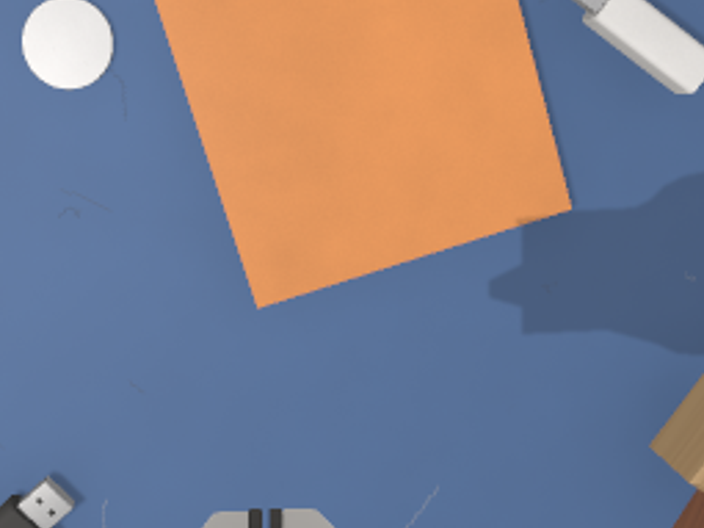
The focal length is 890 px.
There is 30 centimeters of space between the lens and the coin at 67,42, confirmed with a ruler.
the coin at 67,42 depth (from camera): 30 centimeters
